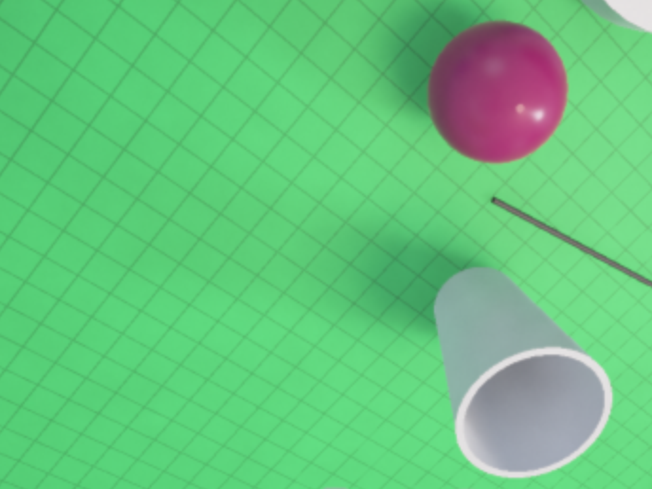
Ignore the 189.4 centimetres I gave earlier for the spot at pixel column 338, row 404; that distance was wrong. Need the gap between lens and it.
32.7 centimetres.
